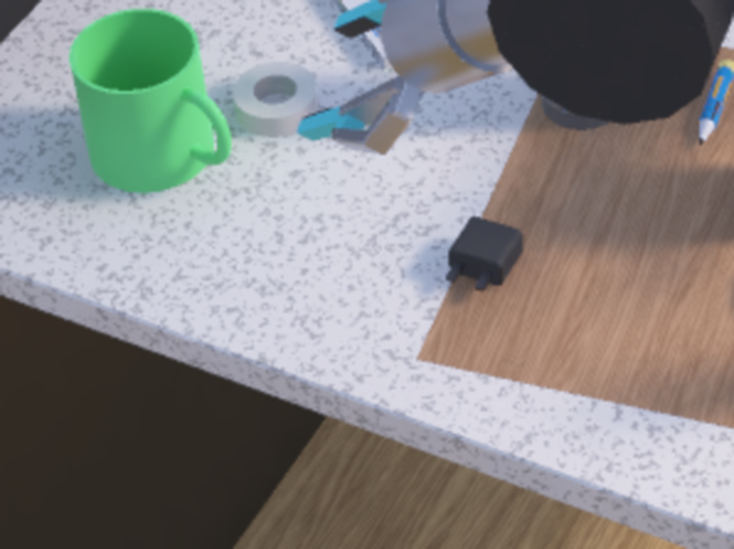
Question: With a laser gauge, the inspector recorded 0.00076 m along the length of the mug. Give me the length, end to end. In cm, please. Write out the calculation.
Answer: 0.00076 m can't be right, so I'll go by the picture.
Depth ≈ 185.3 cm
Edge pixels: (115, 12), (173, 185)
Size in pixels = √((173 − 115)² + (185 − 12)²) = 182 px
Focal length ≈ 2620 px
Actual size = depth × size in pixels ÷ focal length = 185.3 × 182 ÷ 2620 = 12.9 cm
